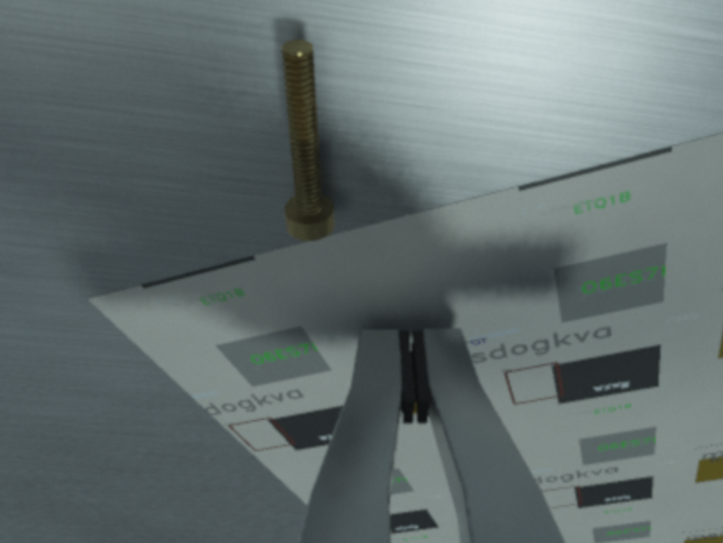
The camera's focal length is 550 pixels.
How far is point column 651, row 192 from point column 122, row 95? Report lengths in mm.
100

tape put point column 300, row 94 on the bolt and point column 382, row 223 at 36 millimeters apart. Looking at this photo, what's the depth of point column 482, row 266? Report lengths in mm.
121

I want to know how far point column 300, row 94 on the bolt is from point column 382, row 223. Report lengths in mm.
36

